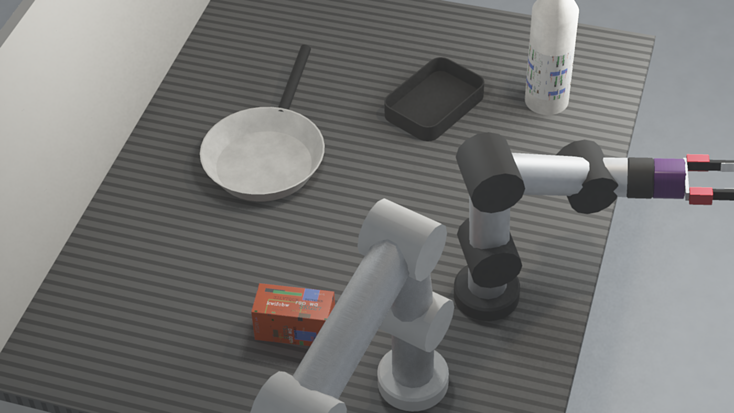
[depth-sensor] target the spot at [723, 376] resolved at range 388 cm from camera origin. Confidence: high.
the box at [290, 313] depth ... 283 cm
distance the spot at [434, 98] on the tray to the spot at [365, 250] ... 104 cm
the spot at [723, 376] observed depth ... 388 cm
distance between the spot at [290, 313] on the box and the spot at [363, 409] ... 25 cm
